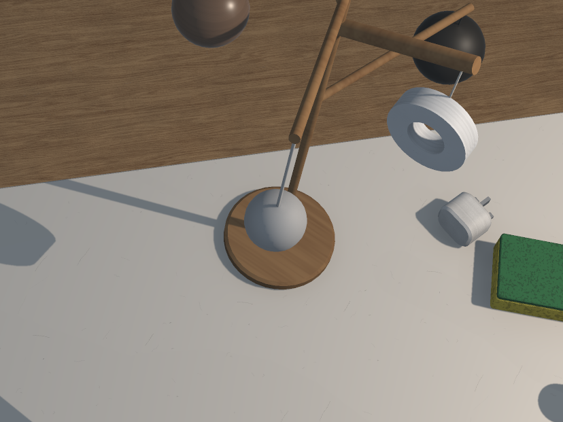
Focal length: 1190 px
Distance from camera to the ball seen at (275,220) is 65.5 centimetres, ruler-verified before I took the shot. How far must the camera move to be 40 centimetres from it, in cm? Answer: 25.5 centimetres
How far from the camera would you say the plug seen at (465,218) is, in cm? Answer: 98.7 centimetres
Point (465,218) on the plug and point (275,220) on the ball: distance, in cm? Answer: 36.7 centimetres
